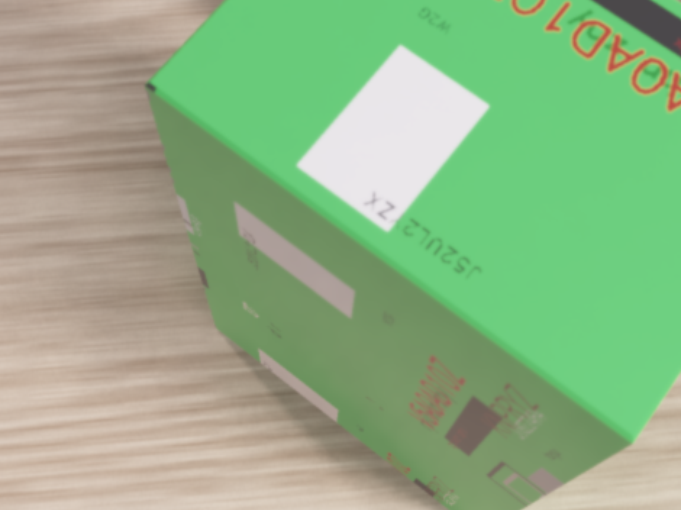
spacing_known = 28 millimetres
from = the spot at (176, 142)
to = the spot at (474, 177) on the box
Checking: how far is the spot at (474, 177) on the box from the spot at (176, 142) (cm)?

2.8 cm.

